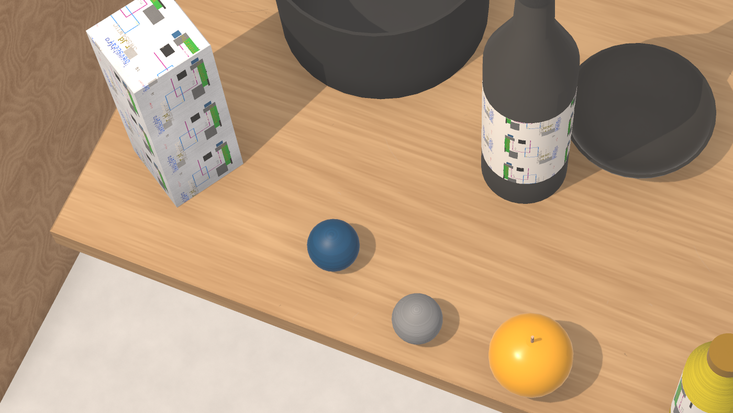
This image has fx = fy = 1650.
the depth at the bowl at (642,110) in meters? 1.47
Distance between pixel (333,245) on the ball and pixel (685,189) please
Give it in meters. 0.31
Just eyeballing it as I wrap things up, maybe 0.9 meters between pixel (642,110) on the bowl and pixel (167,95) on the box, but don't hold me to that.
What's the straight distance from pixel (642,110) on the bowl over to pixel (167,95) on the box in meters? 0.44
